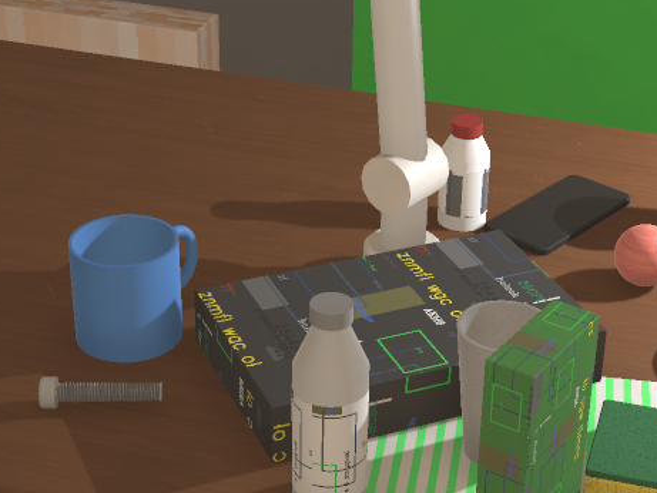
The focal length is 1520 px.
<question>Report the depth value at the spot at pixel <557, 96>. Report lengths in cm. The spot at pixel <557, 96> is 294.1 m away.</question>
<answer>294.1 m can't be right. It looks like about 294.1 cm.</answer>
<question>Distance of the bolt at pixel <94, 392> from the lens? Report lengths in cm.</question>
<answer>approximately 120.8 cm</answer>
